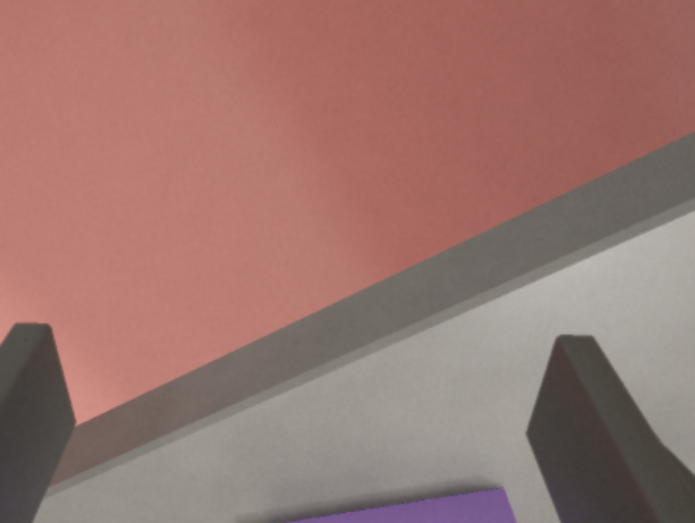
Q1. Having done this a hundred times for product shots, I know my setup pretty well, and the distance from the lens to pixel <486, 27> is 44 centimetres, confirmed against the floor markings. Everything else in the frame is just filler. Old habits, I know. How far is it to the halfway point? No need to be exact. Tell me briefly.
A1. That would be 22 centimetres.

